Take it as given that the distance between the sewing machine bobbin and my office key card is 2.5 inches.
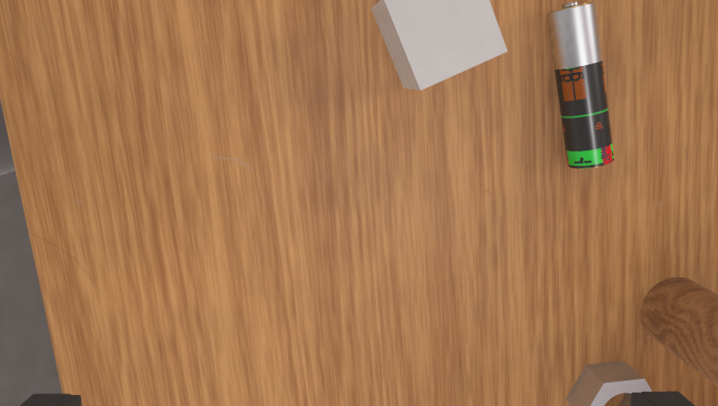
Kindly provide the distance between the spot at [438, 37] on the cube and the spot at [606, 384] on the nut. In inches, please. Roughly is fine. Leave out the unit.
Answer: 5
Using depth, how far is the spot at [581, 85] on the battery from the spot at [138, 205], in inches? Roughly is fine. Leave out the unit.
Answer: 6
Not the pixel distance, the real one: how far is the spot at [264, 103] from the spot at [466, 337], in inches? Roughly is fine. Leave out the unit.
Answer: 4
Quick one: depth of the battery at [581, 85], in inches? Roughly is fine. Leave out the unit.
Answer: 7
